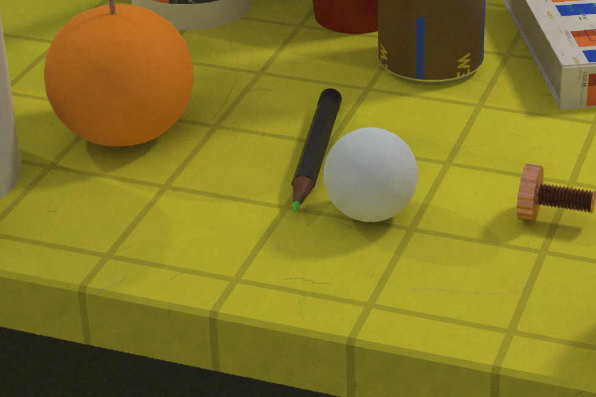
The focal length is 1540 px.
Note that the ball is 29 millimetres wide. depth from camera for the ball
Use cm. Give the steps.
Real size = 2.9 cm (given)
Edges: (323, 174), (417, 174)
Size in the image = 417 − 323 = 94 px
Depth = focal length × real size / size in the image = 1540 × 2.9 / 94 = 47.5 cm
